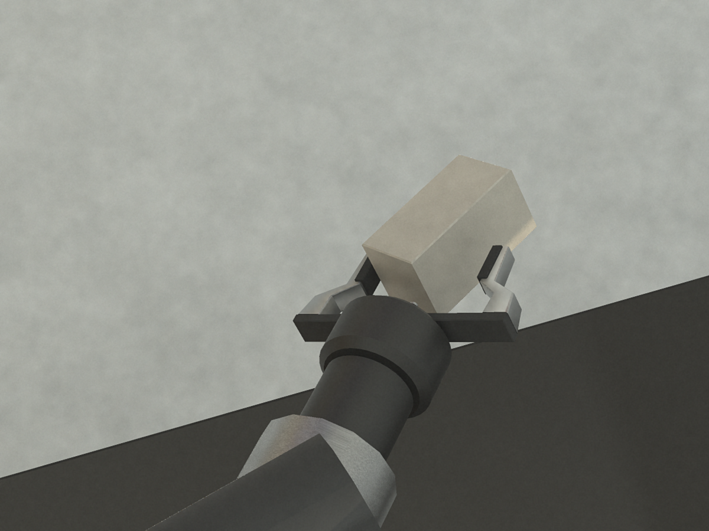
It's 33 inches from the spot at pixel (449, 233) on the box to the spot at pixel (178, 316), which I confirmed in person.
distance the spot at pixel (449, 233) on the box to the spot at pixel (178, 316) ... 33 inches
